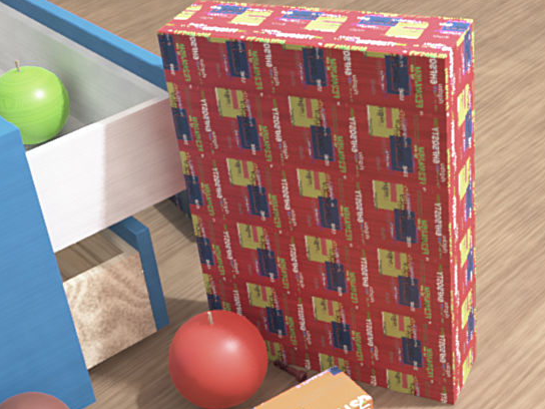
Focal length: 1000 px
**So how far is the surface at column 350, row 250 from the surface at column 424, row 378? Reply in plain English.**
approx 11.3 centimeters

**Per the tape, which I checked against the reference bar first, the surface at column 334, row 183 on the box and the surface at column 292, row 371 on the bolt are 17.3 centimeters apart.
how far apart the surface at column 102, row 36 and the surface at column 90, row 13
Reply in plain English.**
I get 70.3 centimeters.

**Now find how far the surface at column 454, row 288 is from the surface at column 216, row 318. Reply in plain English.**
Straight line: 17.3 centimeters.

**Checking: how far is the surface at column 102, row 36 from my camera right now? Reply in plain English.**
It's 79.2 centimeters away.

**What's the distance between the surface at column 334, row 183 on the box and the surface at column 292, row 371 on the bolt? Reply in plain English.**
The answer is 17.3 centimeters.

